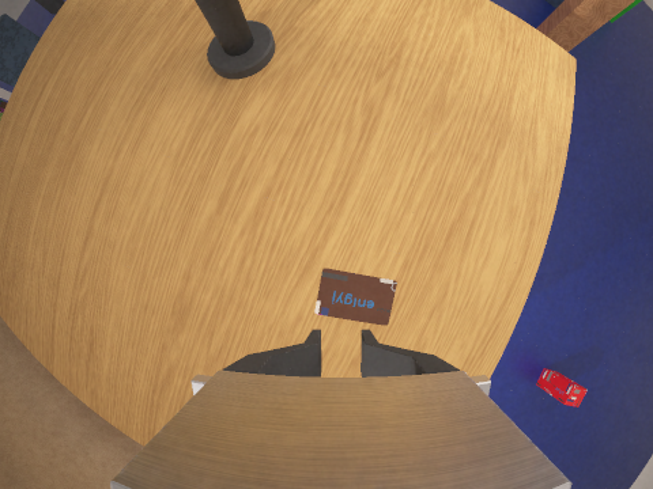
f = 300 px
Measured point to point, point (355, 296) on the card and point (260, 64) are 306mm apart.
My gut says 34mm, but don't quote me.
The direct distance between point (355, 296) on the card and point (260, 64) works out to 306mm.
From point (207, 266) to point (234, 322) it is 73mm.
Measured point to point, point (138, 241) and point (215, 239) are 117mm apart.
